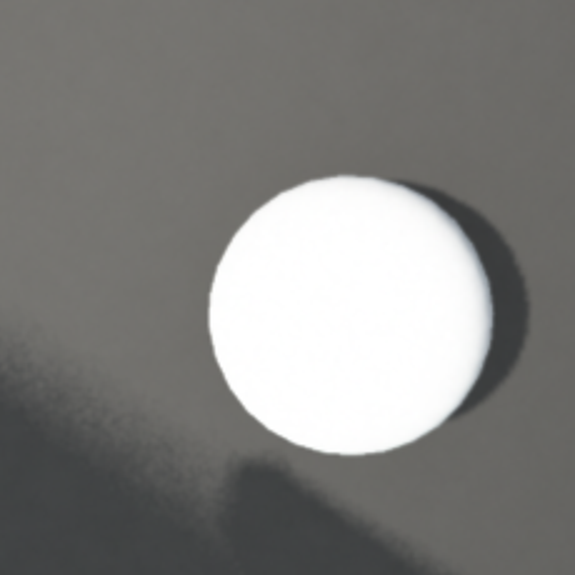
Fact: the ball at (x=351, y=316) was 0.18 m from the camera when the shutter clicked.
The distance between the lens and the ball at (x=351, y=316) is 0.18 m.
